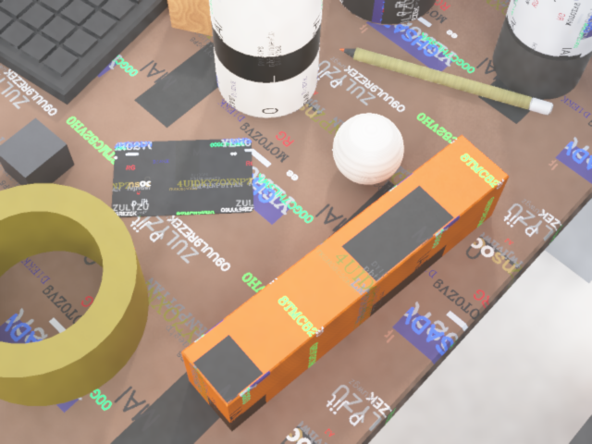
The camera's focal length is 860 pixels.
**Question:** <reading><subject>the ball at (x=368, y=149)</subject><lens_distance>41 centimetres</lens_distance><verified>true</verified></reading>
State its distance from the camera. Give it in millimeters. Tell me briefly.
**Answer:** 410 mm from the camera.

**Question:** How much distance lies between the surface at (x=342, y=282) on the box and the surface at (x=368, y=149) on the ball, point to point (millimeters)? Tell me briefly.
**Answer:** 75 mm

